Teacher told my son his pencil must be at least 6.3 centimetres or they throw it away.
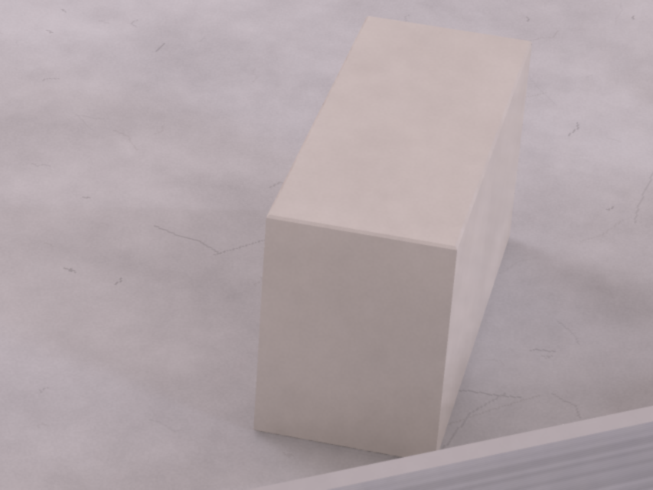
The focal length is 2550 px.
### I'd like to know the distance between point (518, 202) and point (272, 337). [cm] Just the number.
18

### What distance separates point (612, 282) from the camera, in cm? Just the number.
87.8

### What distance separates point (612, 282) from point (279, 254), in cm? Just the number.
16.8

